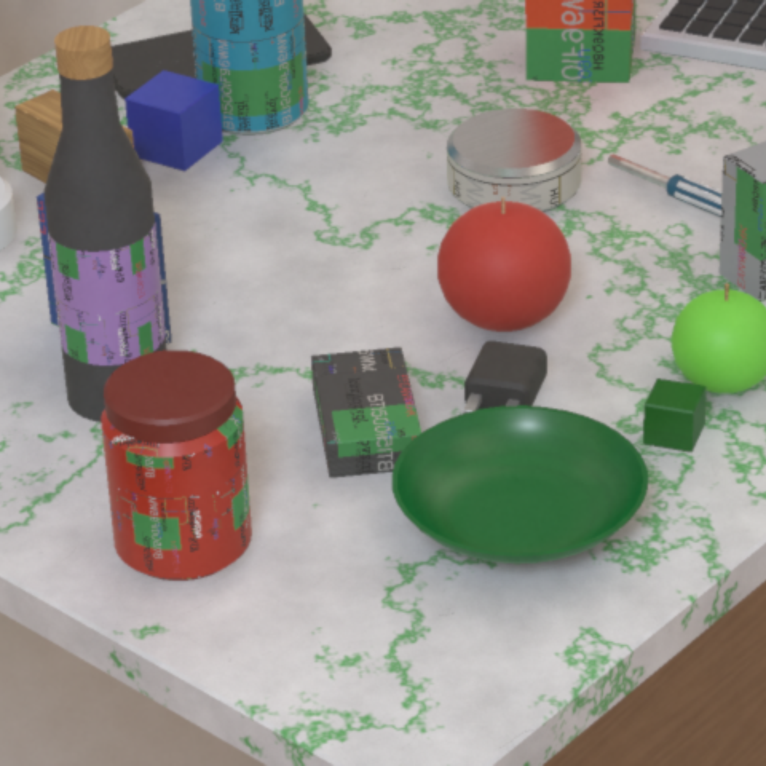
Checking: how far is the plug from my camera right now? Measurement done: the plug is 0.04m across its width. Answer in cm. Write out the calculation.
Physical span = 4.0 cm (from the question)
Edges: (468, 376), (543, 380)
Span in pixels = √((543 − 468)² + (380 − 376)²) = 75 px
Focal length ≈ 2970 px
Distance = focal length × physical span / span in pixels = 2970 × 4.0 / 75 = 158.4 cm
